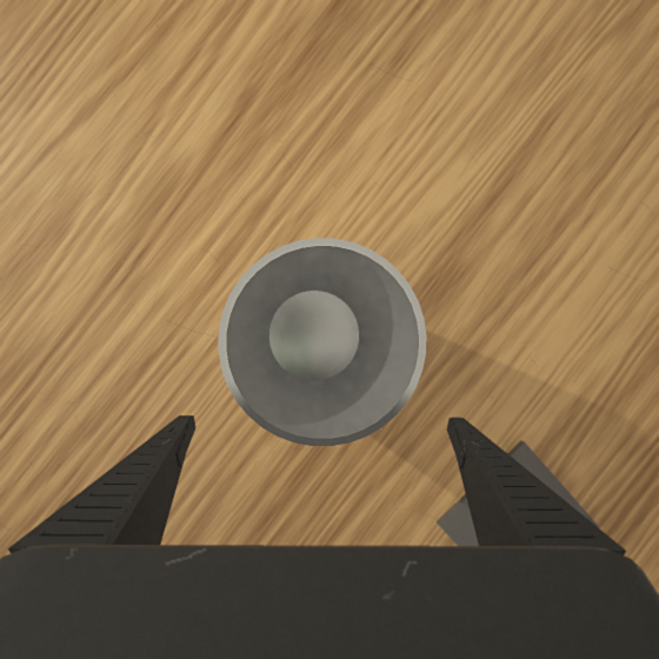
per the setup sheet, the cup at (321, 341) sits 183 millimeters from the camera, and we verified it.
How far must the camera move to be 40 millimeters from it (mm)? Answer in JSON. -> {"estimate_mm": 143}
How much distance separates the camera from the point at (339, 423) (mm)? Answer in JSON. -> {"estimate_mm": 137}
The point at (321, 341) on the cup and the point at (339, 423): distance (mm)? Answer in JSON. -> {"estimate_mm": 53}
